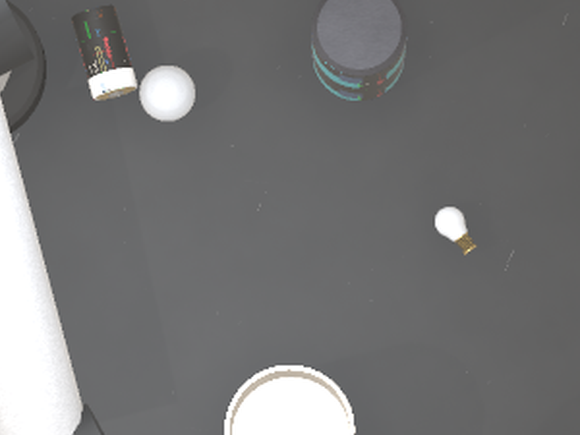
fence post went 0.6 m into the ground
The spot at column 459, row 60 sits 2.7 m from the camera.
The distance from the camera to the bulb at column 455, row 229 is 2.6 m.
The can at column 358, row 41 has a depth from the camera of 2.5 m.
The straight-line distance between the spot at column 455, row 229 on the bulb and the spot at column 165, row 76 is 0.2 m.
